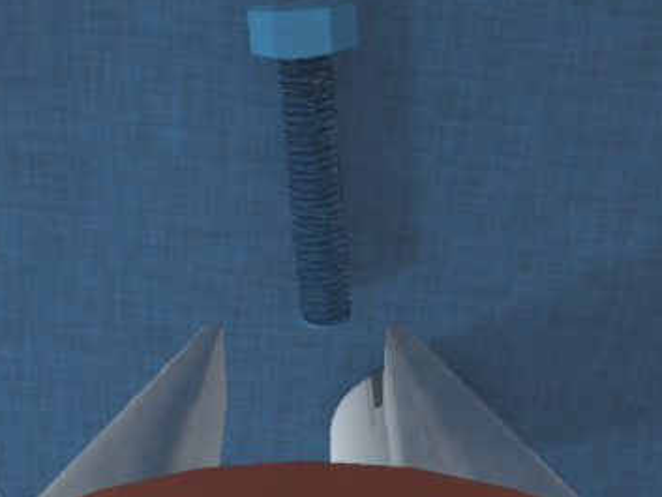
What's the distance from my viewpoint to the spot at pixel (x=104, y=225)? 22.4 centimeters
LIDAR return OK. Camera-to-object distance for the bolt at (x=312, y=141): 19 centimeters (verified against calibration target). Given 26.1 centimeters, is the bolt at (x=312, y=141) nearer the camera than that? yes
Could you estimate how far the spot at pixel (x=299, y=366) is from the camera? 23.9 centimeters
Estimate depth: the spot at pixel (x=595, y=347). 23.8 centimeters
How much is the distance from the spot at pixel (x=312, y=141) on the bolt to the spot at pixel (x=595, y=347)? 11.8 centimeters
